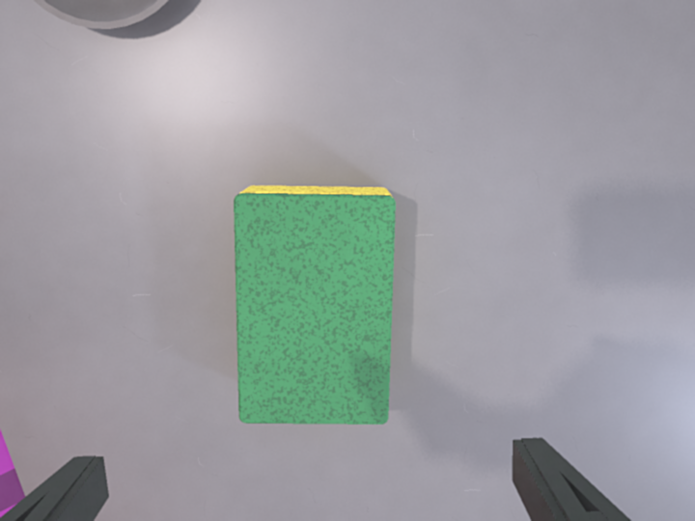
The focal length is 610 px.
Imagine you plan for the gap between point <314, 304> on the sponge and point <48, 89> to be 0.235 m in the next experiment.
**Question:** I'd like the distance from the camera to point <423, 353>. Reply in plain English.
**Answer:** The distance between the lens and point <423, 353> is 0.332 m.

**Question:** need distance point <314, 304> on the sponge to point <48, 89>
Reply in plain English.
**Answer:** As the crow flies, point <314, 304> on the sponge to point <48, 89> is 0.169 m.

